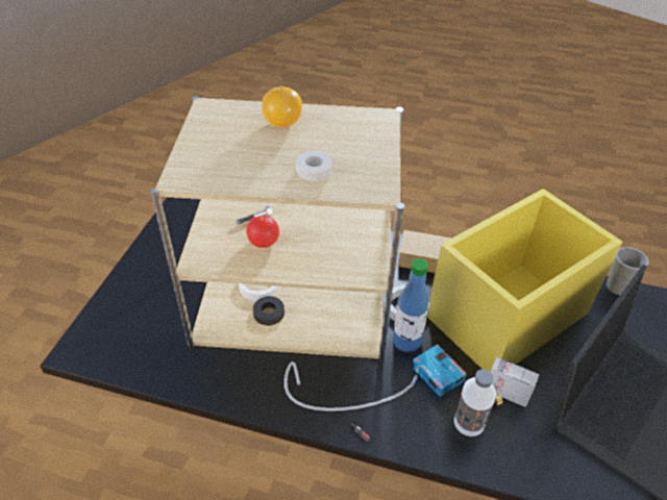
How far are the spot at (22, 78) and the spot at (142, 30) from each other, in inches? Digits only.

25.5

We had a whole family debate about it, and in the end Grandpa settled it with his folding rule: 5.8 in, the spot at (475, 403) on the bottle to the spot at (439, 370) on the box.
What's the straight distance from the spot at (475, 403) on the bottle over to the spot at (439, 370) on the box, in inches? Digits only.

5.8

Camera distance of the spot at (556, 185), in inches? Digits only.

108.3

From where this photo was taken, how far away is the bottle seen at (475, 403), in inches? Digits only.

41.6

